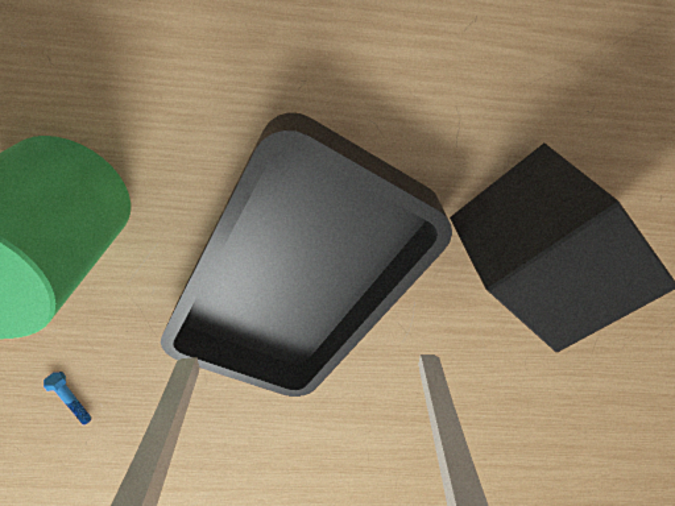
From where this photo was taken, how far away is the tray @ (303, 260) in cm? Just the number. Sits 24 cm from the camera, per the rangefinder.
24
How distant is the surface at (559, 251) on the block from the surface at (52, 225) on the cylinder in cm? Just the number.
20.9
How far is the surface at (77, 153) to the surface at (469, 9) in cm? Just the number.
19.4
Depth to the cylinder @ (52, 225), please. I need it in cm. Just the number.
15.9
